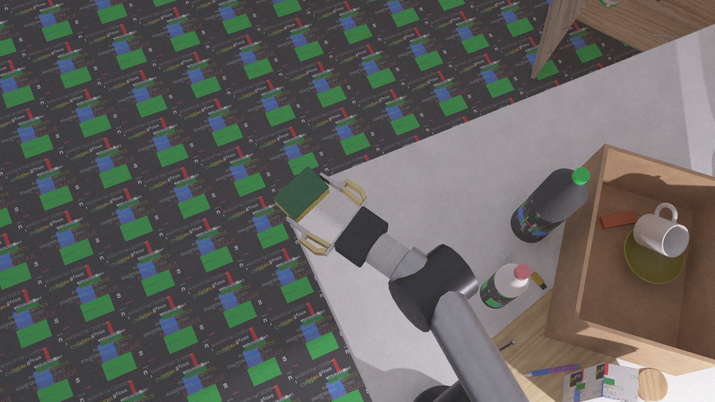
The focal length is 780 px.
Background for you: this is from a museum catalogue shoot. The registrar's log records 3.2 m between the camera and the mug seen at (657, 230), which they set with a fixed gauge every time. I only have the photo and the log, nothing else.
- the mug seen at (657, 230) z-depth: 3.2 m
